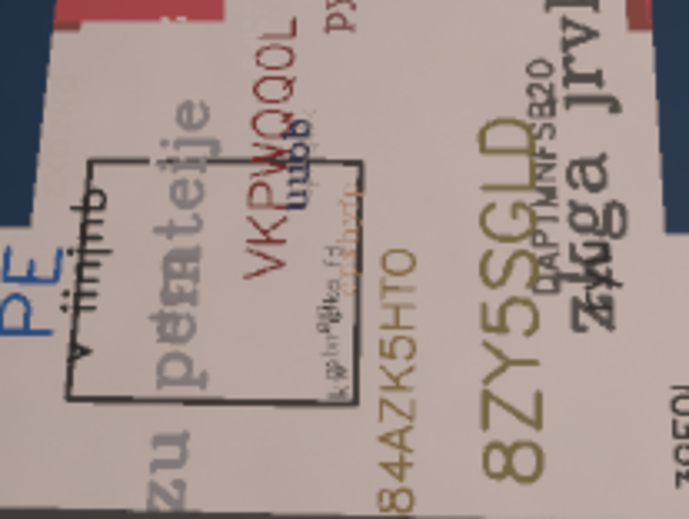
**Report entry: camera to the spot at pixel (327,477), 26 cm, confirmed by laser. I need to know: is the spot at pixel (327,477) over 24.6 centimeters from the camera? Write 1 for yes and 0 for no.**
1

